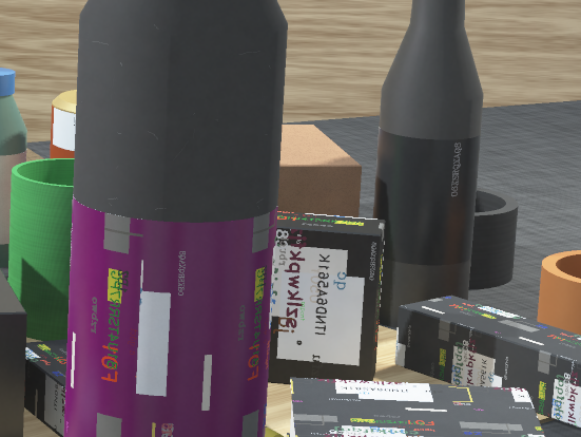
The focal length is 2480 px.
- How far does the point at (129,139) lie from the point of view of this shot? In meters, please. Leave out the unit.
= 1.017
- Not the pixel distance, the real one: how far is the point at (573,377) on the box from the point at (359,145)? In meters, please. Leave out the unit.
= 0.718
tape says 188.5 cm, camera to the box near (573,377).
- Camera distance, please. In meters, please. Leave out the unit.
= 1.885
